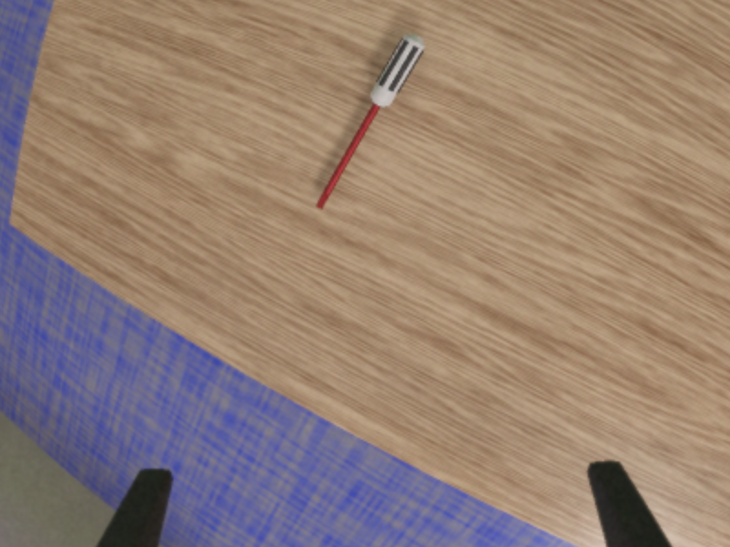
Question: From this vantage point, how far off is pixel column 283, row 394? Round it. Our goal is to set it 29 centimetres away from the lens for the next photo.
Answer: 38 centimetres

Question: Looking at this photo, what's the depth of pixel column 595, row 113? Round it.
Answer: 28 centimetres

